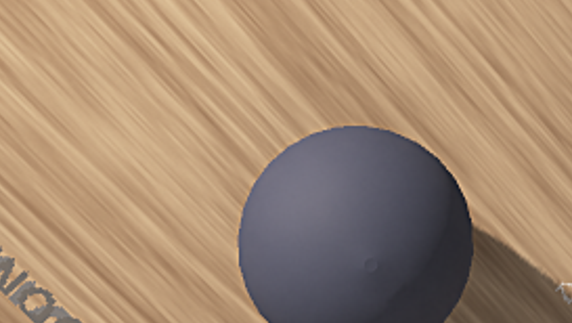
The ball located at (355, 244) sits 0.239 m from the camera.
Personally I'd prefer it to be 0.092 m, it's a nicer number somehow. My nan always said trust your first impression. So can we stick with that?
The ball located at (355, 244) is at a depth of 0.239 m.
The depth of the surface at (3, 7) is 0.297 m.
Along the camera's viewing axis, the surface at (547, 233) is 0.308 m out.
